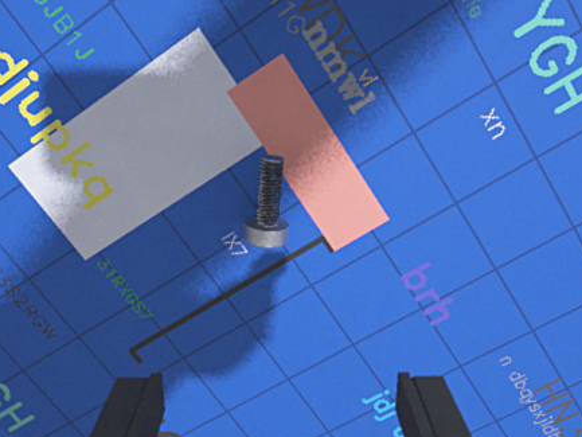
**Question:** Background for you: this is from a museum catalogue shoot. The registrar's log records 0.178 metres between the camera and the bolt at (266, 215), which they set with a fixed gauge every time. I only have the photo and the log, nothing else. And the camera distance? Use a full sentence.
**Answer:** Measured from the camera, the bolt at (266, 215) is 0.178 metres away.

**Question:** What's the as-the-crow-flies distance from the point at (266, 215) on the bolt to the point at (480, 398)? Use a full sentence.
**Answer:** Taking depth into account, the point at (266, 215) on the bolt and the point at (480, 398) are 0.122 metres apart.

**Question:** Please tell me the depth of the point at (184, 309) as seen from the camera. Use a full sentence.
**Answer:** The camera is separated from the point at (184, 309) by 0.205 metres.

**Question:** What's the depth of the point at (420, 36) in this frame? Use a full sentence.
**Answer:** The distance between the lens and the point at (420, 36) is 0.166 metres.

